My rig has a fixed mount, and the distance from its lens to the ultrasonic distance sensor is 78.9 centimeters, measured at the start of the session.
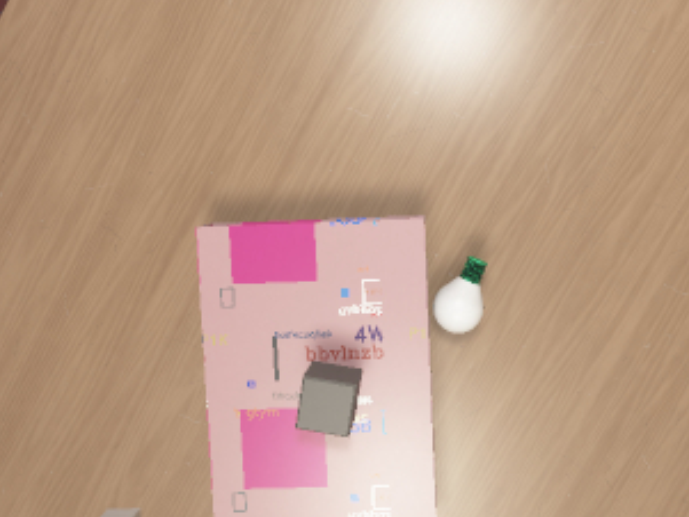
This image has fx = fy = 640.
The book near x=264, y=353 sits 40.8 centimeters from the camera.
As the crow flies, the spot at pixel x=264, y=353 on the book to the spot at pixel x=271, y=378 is 1.6 centimeters.
